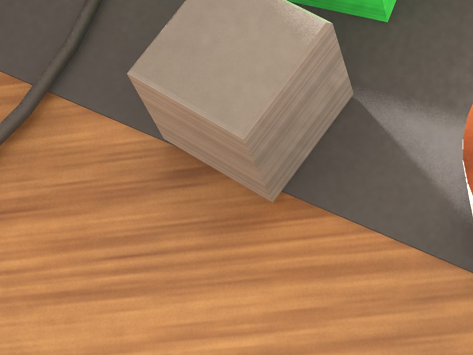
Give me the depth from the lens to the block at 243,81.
42.5 cm
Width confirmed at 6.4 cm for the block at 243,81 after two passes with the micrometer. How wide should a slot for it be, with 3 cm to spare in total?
9.4 cm
